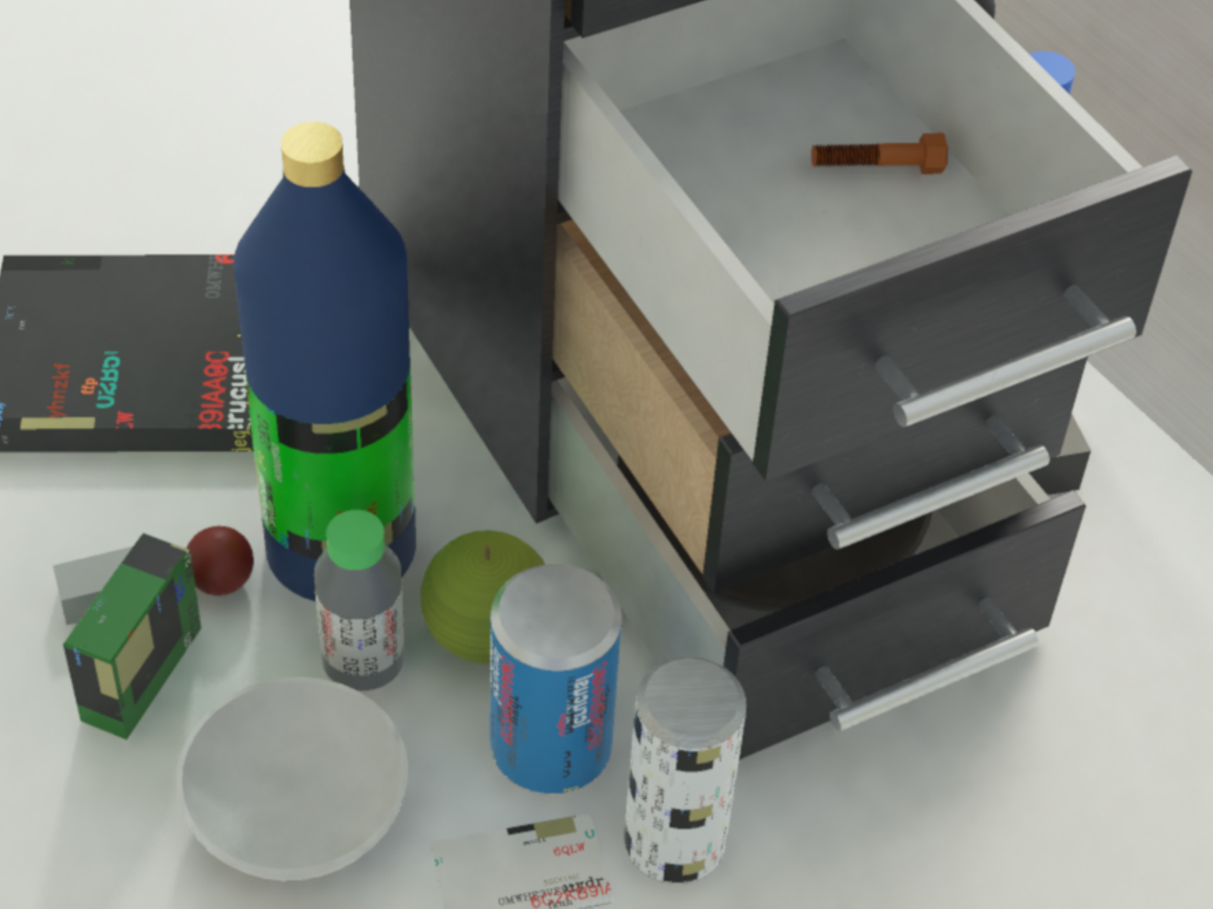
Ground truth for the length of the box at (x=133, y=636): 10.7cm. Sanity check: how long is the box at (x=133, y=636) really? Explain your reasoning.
True size ~ 10.7 cm (from the question)
So the length is 10.7 cm.
